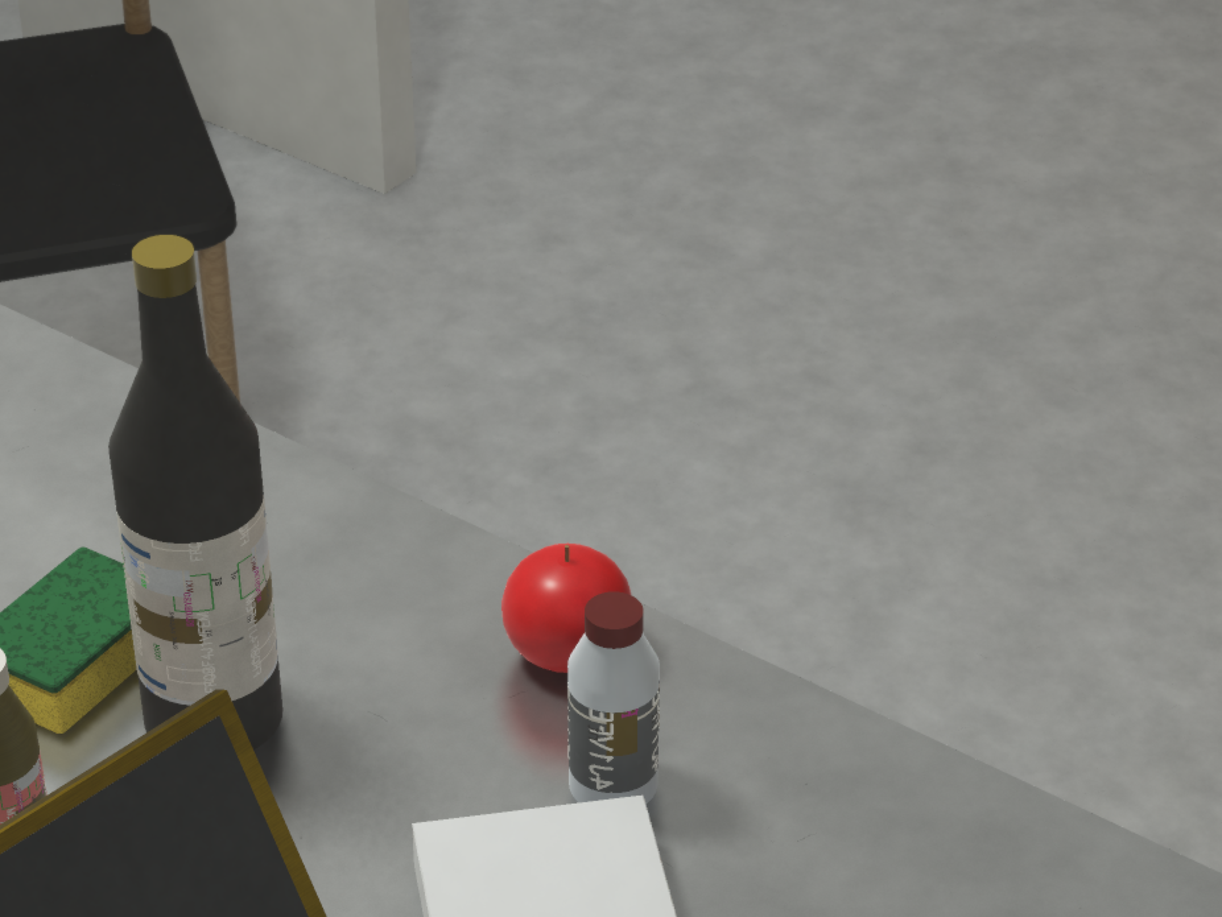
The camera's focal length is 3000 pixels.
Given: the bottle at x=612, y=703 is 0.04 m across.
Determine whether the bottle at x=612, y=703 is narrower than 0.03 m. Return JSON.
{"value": false}

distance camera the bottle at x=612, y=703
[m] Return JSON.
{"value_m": 1.31}

